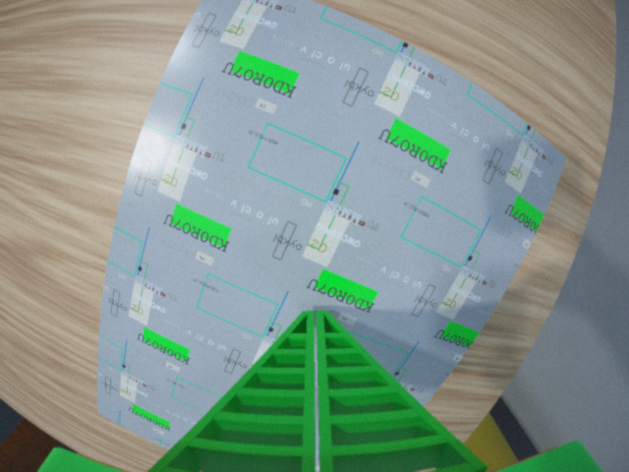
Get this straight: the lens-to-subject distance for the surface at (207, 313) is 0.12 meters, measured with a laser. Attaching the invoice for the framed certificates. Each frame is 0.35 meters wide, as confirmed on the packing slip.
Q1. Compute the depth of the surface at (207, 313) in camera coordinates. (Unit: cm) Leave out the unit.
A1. 12

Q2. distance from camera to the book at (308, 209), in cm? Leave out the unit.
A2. 10.9

